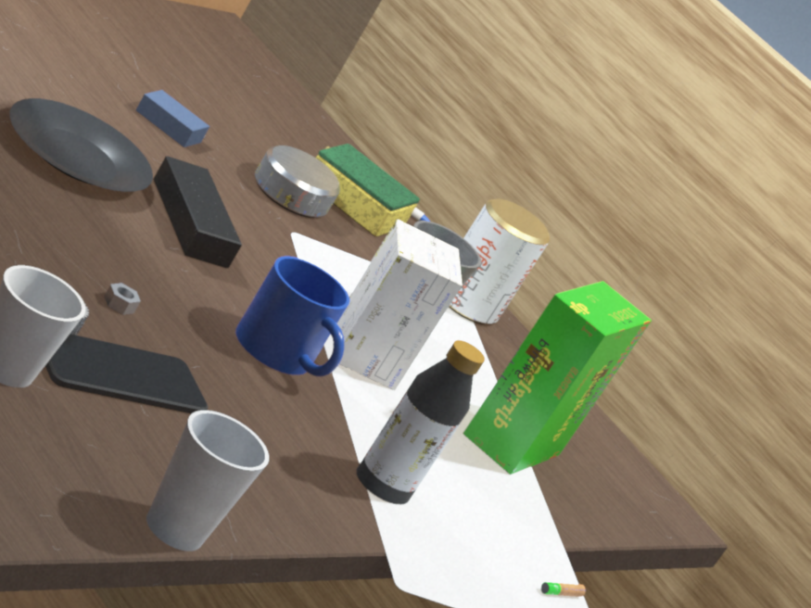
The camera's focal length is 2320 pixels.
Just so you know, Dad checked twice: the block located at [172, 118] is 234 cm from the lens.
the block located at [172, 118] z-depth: 234 cm
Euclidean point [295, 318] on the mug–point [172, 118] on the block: 40 cm
